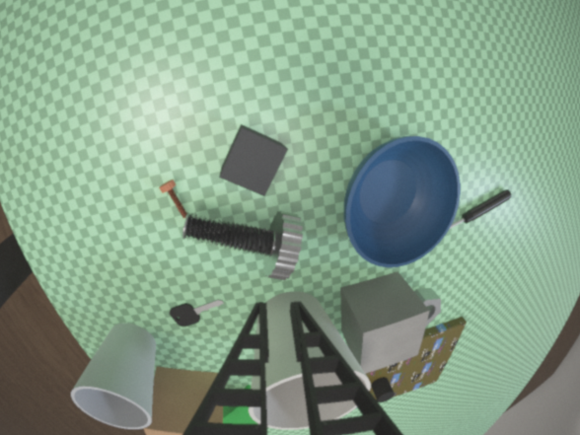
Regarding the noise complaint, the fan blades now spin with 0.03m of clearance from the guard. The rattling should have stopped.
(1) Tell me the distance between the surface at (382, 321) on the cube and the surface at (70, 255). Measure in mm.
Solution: 272 mm
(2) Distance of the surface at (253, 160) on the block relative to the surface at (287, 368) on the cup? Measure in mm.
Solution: 132 mm
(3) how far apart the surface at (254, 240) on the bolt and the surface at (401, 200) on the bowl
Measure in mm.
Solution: 128 mm
